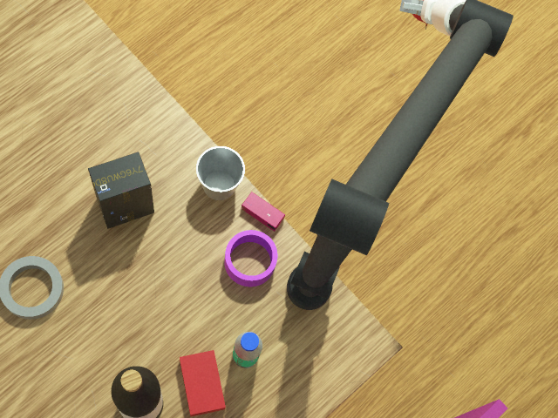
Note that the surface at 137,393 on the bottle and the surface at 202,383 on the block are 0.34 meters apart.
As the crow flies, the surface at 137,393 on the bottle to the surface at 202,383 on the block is 0.34 meters.
